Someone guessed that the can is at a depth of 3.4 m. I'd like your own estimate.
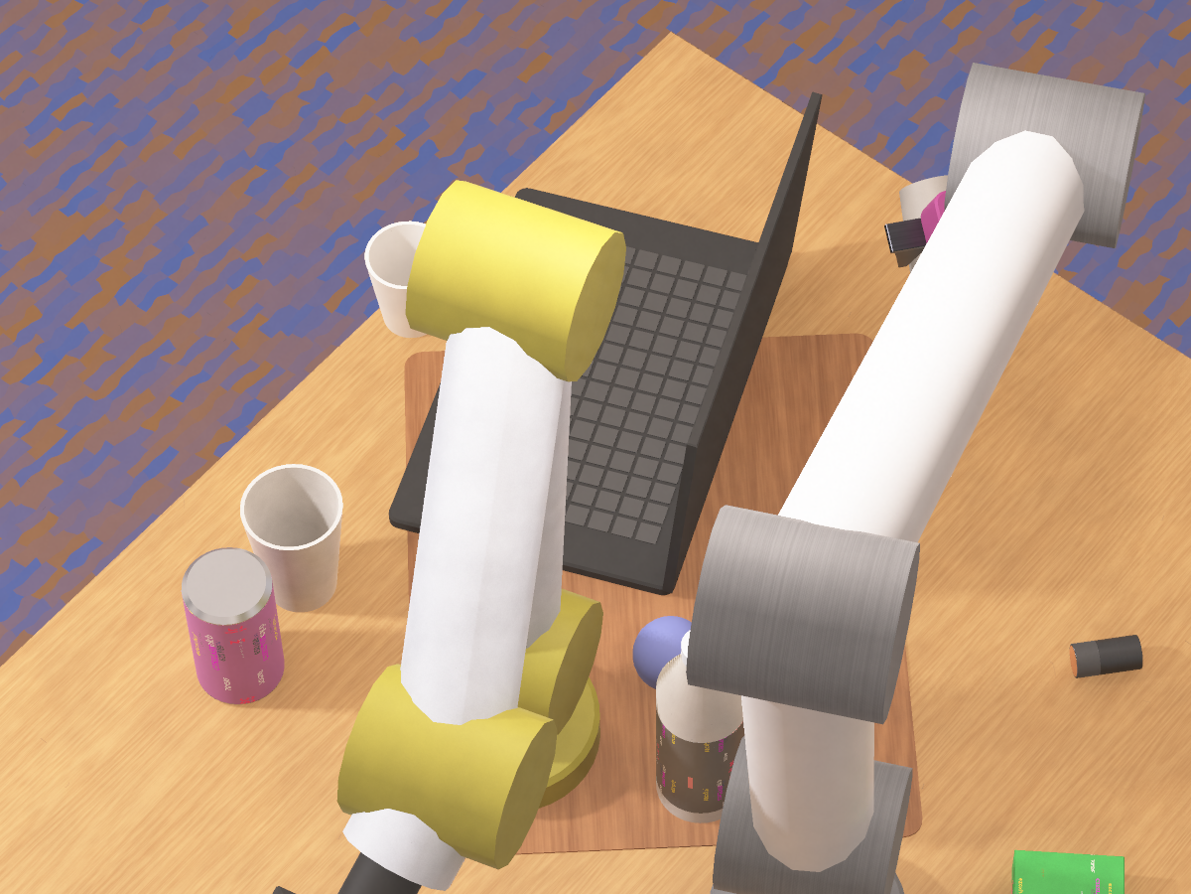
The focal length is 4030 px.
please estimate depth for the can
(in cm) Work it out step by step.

Actual size ≈ 6.5 cm
Opposite edges: (189, 633), (277, 618)
Size in the image = √((277 − 189)² + (633 − 618)²) = 89 px
Distance = focal length × actual size ÷ size in the image = 4030 × 6.5 ÷ 89 = 294.3 cm
